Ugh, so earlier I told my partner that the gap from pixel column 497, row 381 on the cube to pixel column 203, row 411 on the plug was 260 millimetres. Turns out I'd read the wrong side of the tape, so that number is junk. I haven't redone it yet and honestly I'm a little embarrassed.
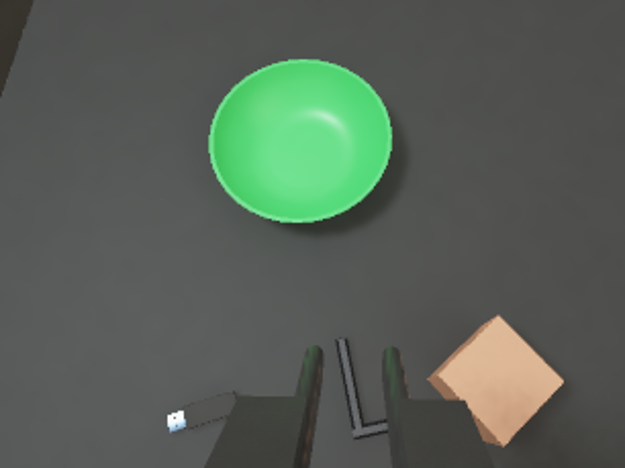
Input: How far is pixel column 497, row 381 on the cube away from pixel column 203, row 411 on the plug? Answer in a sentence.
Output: The 3D distance between pixel column 497, row 381 on the cube and pixel column 203, row 411 on the plug comes to 208 millimetres.
